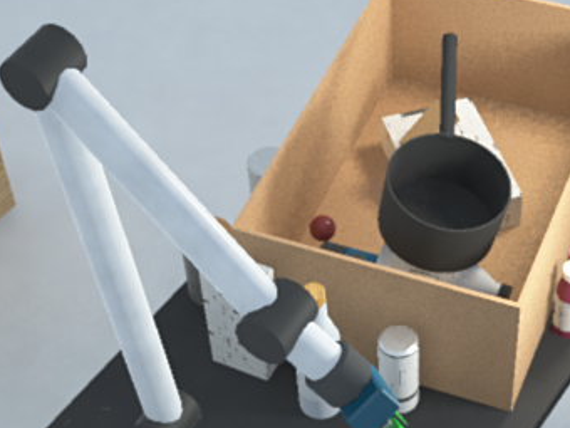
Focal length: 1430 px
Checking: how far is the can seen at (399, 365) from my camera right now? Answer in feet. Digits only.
6.1
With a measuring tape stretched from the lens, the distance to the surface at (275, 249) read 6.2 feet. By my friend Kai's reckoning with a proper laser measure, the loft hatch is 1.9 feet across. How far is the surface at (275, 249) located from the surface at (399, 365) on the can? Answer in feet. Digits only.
0.7
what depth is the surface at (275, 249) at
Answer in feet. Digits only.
6.2
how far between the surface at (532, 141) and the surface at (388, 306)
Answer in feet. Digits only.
1.8
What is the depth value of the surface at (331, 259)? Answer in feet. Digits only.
6.1
